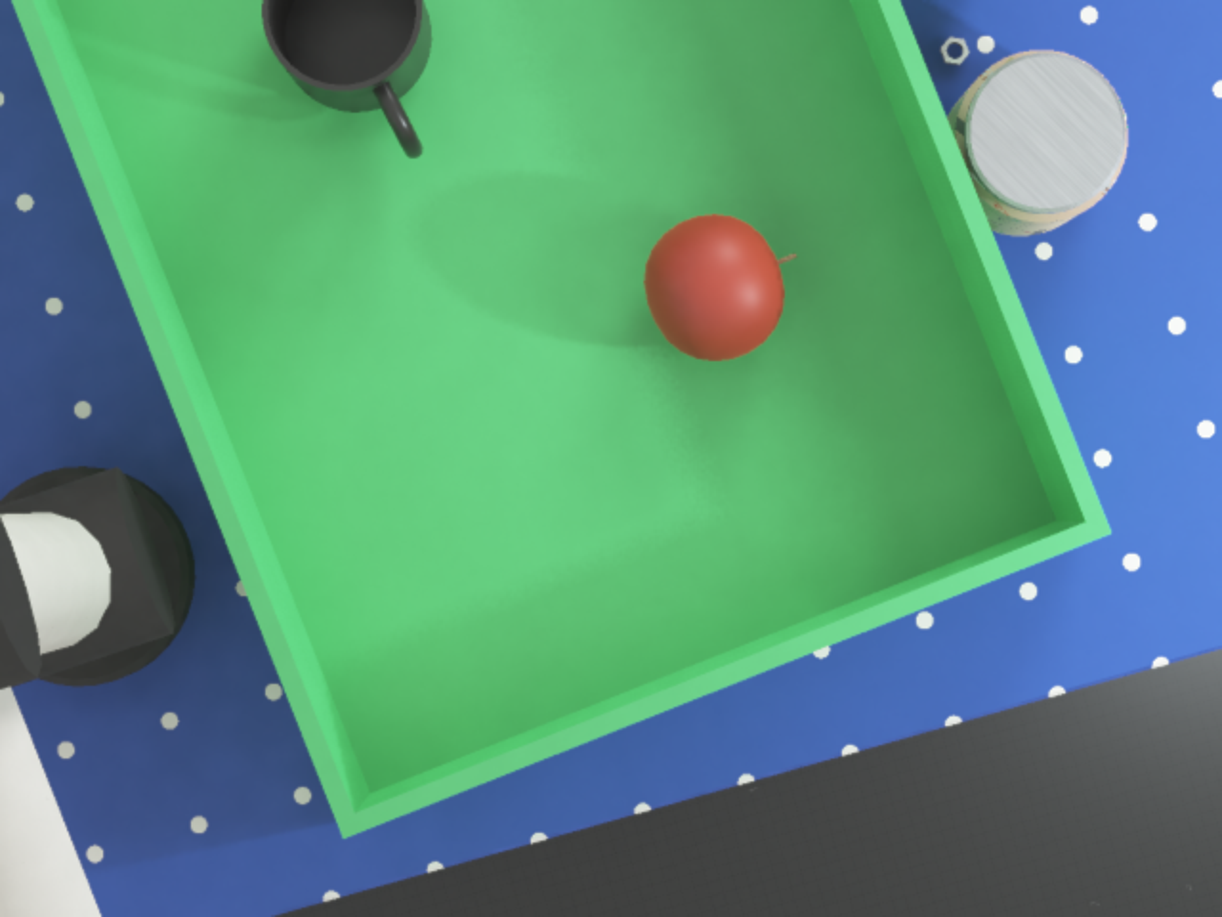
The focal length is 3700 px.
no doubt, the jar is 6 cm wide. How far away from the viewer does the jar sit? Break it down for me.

True size: about 6.0 cm (from the question)
Endpoints: (966, 168), (1121, 106)
Size in the image = sqrt((1121 - 966)^2 + (168 - 106)^2) = 167 px
Distance = focal length * true size / size in the image = 3700 * 6.0 / 167 = 132.9 cm
